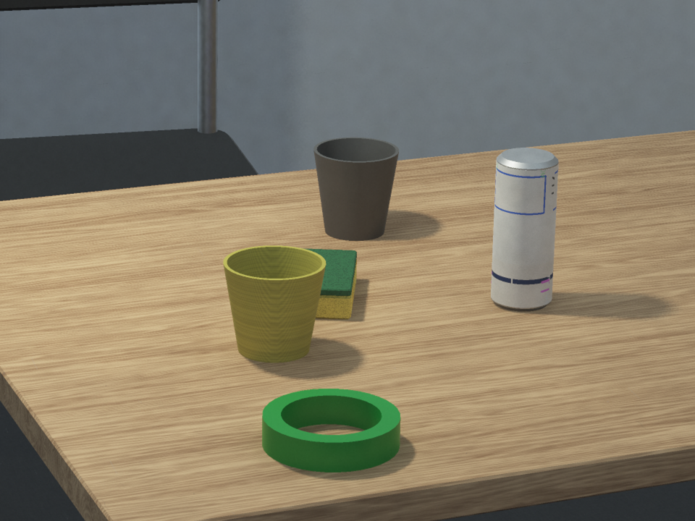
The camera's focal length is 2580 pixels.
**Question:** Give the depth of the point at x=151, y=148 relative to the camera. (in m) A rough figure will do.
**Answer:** 3.5

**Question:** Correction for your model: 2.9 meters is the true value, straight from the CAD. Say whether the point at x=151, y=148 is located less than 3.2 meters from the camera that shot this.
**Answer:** yes

